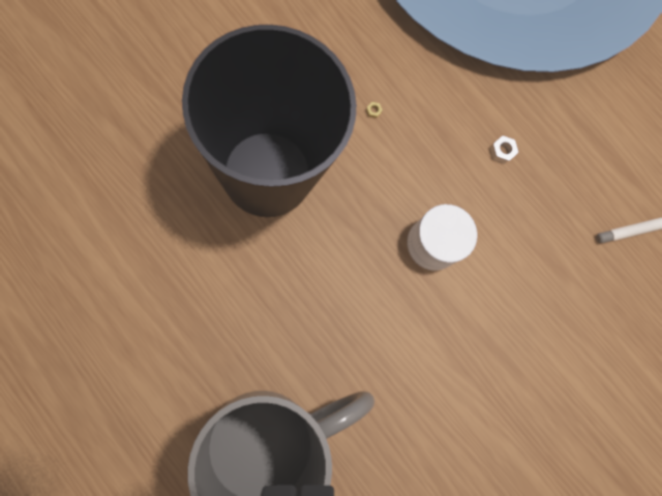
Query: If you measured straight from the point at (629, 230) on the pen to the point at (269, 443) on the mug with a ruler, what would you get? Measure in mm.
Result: 296mm
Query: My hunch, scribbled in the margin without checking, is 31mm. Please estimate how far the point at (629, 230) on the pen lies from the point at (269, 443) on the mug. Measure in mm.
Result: 296mm
